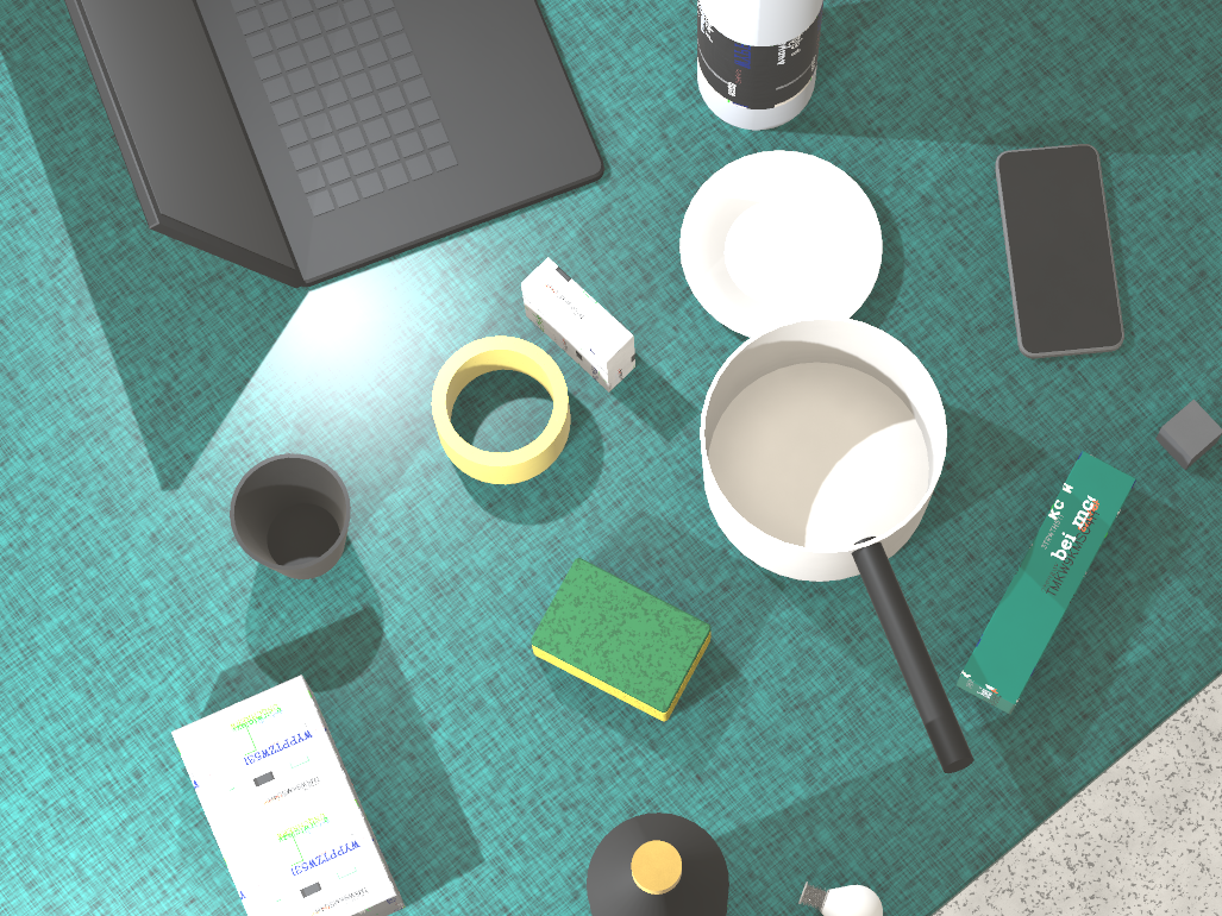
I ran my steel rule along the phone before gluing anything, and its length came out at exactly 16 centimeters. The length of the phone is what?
16 centimeters

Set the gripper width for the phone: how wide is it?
Roughly 8 centimeters

